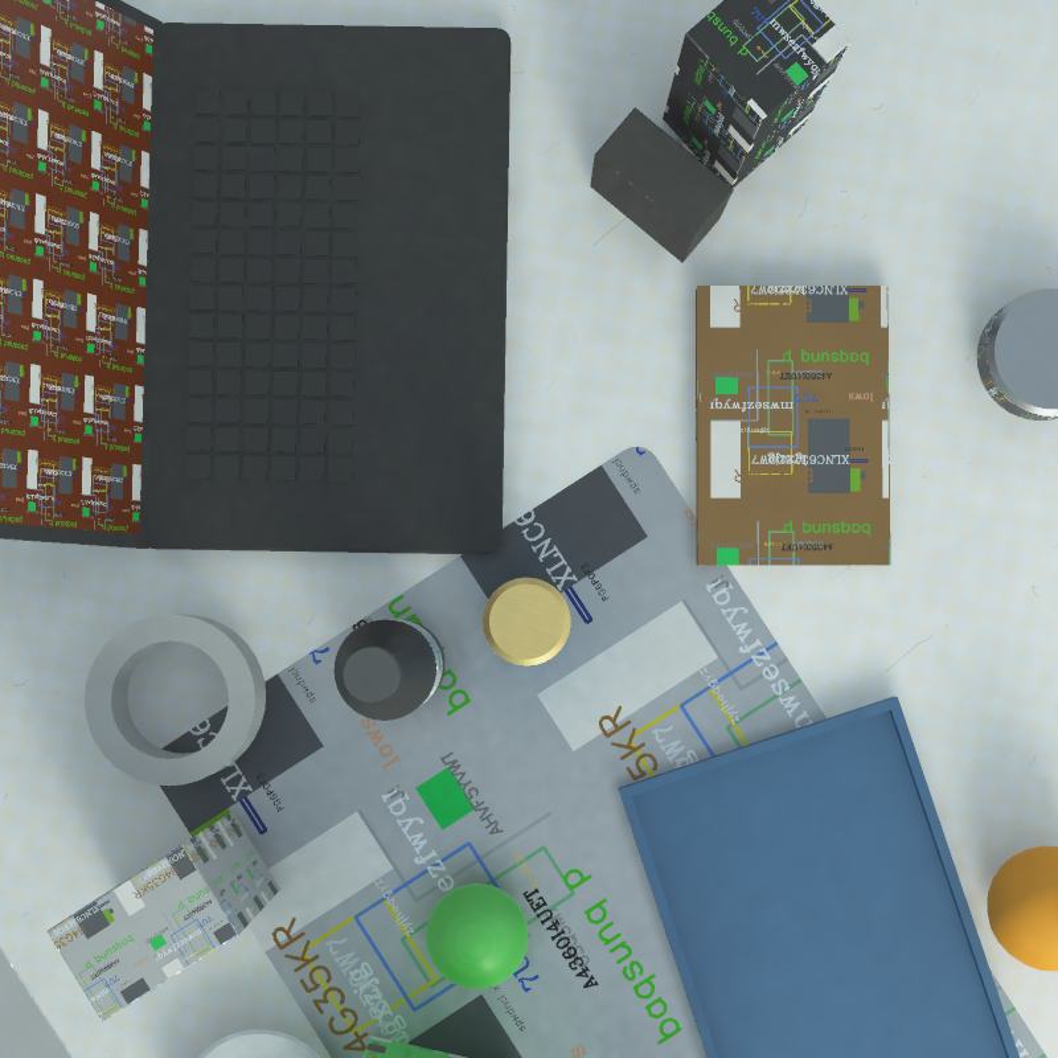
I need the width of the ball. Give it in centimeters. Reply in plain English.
Something like 6.4 centimeters.

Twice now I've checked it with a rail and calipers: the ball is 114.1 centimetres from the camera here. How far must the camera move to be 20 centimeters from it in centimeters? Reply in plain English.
Going by the figure you gave, it's 94.1 centimeters.

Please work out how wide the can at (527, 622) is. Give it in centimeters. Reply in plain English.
5.2 centimeters

